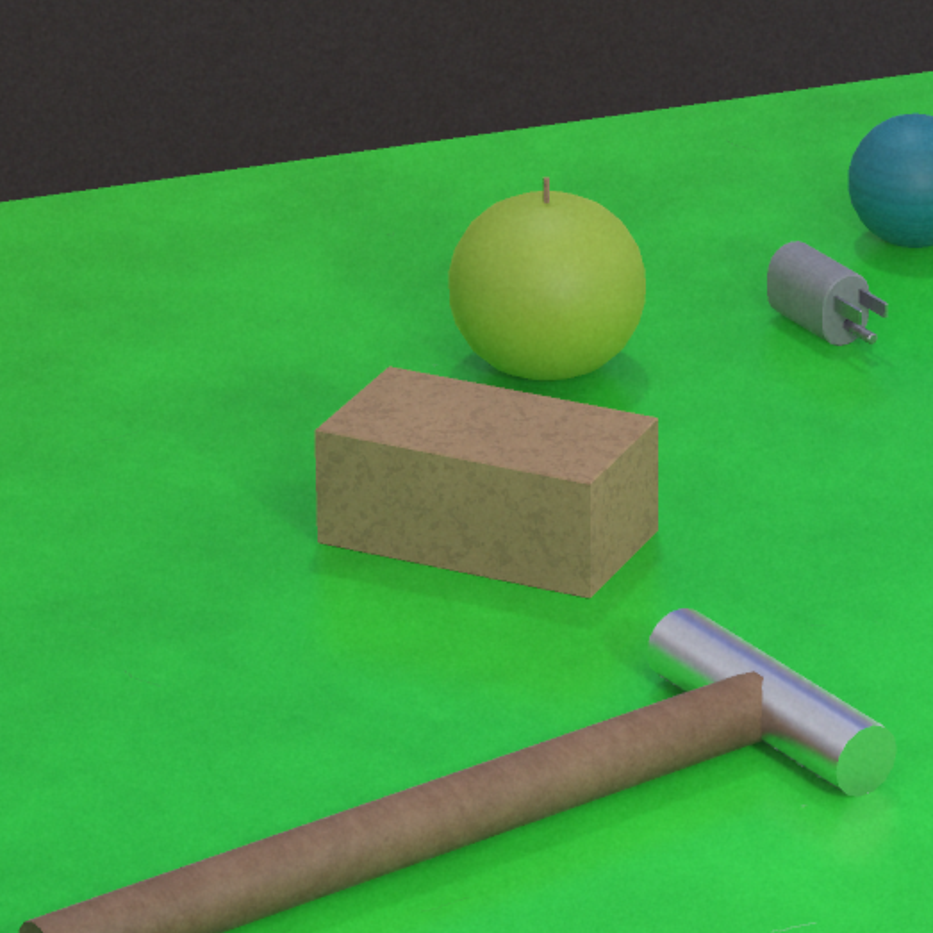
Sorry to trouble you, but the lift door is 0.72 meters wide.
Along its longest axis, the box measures 0.13 meters.
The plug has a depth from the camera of 2.26 meters.
